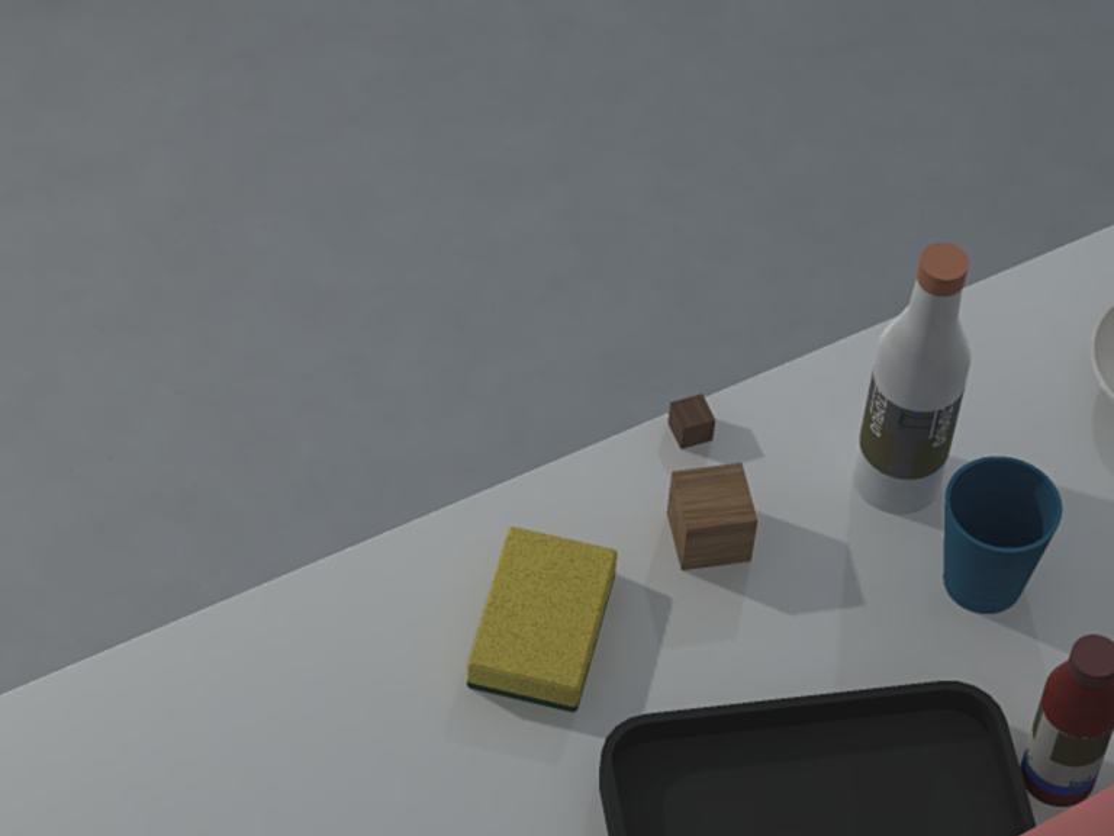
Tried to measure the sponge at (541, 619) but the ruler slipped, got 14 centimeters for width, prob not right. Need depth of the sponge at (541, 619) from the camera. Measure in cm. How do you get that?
Physical size ≈ 7.5 cm
Edges: (487, 603), (599, 634)
Apparent size = √((599 − 487)² + (634 − 603)²) = 116 px
Focal length ≈ 3440 px
Depth = focal length × physical size ÷ apparent size = 3440 × 7.5 ÷ 116 = 222.4 cm
